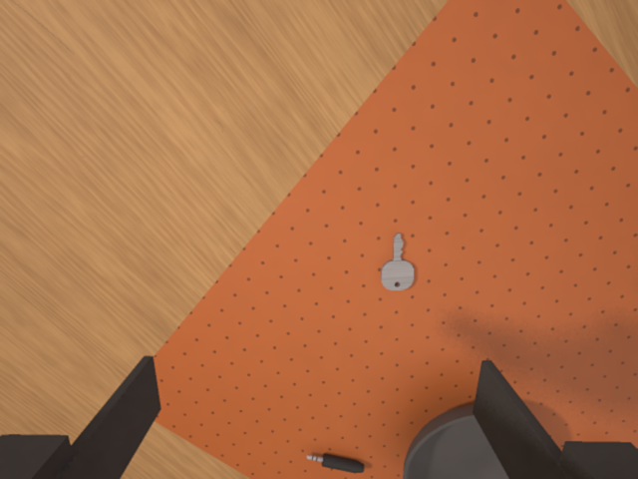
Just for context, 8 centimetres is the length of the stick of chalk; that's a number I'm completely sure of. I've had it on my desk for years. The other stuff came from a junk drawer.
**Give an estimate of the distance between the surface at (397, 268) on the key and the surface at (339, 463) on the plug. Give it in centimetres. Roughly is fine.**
18 centimetres

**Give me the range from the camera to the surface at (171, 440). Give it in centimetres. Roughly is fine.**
28 centimetres

